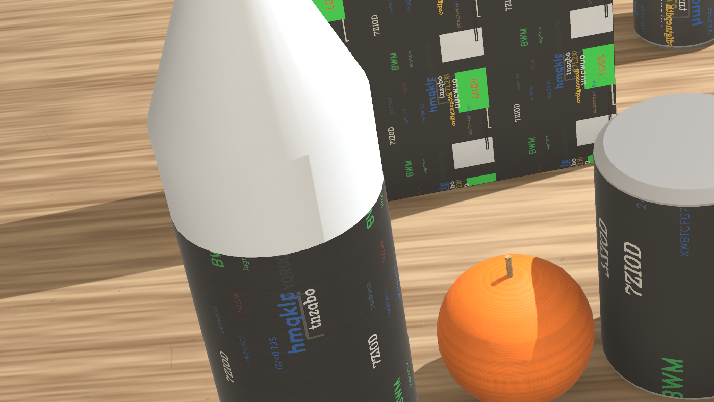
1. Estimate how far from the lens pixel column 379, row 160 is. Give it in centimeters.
49.6cm
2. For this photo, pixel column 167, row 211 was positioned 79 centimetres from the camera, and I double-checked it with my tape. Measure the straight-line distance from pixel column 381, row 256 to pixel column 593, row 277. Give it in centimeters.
20.7cm
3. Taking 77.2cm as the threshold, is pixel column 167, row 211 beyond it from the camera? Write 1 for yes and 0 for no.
1
